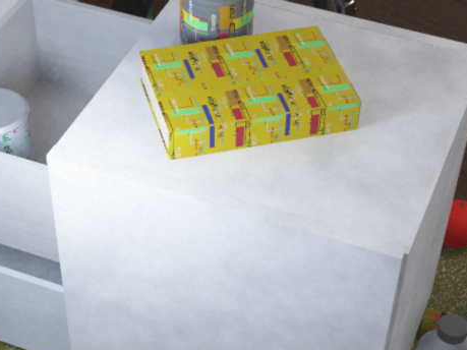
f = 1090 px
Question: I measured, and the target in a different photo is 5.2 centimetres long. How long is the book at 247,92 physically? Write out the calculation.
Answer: Distance from the camera ~ 98.6 cm
Edges: (150, 106), (345, 74)
Apparent size = sqrt((345 - 150)**2 + (106 - 74)**2) = 198 px
True size = distance from the camera * apparent size / focal length = 98.6 * 198 / 1090 = 17.9 cm
